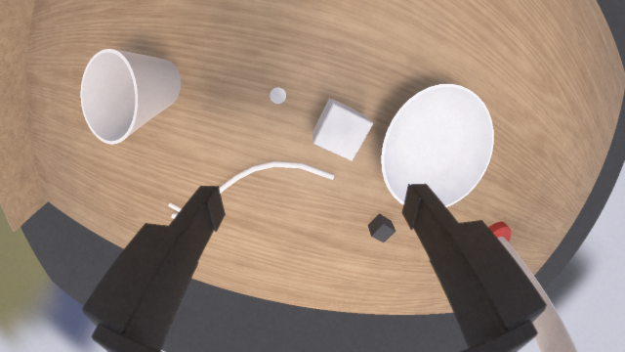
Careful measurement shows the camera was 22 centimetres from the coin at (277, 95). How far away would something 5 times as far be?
110 centimetres
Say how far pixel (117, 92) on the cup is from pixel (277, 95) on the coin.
18.1 centimetres
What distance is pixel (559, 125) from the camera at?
22.2 centimetres
